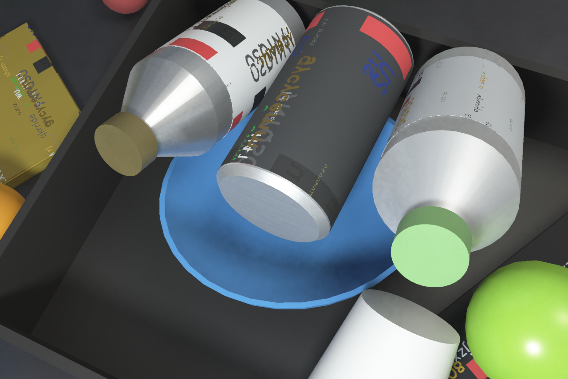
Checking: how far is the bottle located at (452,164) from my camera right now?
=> That's 27.1 centimetres.
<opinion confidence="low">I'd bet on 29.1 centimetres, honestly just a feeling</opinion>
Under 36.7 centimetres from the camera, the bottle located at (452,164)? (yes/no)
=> Yes.
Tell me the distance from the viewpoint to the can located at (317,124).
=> 32.9 centimetres, roughly.
